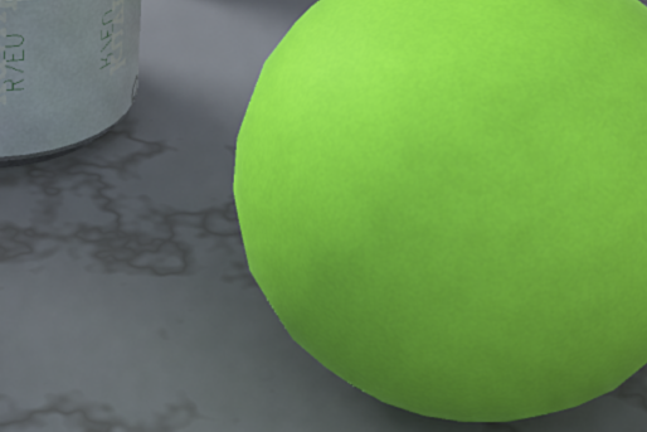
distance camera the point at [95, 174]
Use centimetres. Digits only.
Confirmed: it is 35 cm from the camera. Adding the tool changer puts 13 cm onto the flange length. 35
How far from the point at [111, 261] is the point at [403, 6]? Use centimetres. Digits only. 8.9
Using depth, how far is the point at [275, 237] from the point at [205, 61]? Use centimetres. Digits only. 13.7
